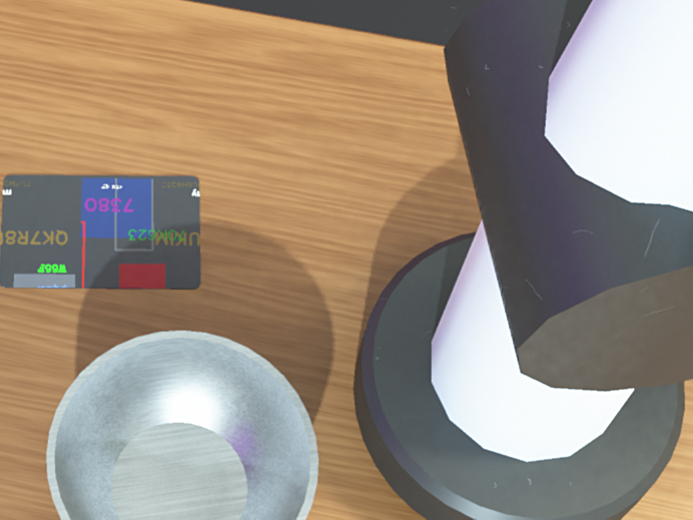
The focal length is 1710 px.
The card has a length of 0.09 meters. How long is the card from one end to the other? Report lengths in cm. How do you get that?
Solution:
Real size = 9.0 cm (as stated)
No estimate is needed, so the answer is 9.0 cm.
